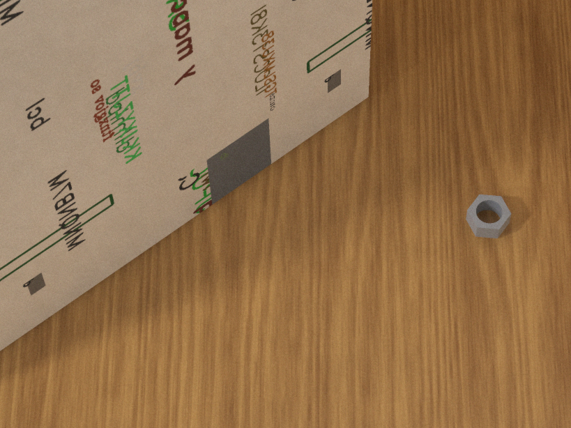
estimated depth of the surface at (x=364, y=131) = 581 millimetres
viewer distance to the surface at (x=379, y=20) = 604 millimetres
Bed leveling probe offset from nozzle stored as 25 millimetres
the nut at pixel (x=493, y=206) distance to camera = 561 millimetres
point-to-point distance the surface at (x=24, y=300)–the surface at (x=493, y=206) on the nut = 160 millimetres
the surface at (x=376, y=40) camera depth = 600 millimetres
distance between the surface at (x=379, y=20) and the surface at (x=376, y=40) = 9 millimetres
